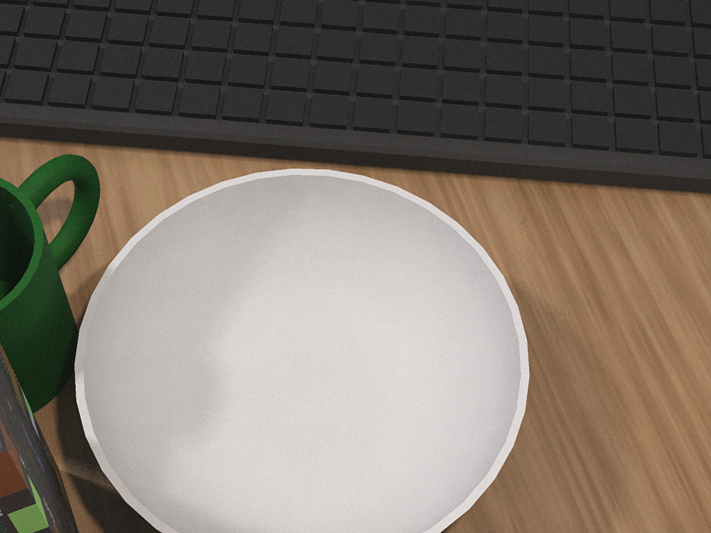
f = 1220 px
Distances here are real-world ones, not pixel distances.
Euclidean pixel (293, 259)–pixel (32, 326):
11 centimetres.
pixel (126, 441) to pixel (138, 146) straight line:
15 centimetres.
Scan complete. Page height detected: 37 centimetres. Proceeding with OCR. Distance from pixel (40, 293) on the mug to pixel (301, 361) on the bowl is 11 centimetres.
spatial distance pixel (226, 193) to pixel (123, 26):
13 centimetres.
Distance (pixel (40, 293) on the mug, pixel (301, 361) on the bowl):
11 centimetres.
